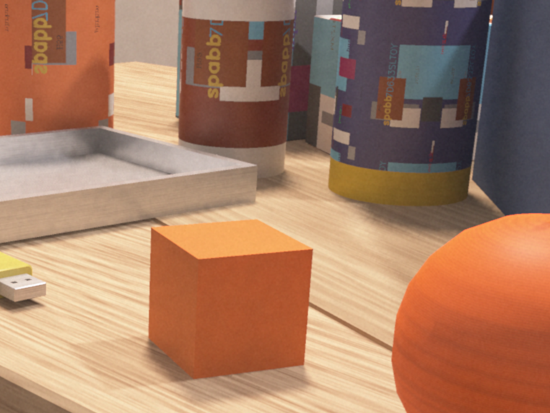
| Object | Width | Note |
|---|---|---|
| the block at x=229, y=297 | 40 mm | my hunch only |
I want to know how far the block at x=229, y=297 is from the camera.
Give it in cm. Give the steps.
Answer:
Real size ~ 4.6 cm
Endpoints: (149, 297), (308, 301)
Apparent size = sqrt((308 - 149)**2 + (301 - 297)**2) = 159 px
Focal length ~ 1100 px
Depth = focal length * real size / apparent size = 1100 * 4.6 / 159 = 31.8 cm
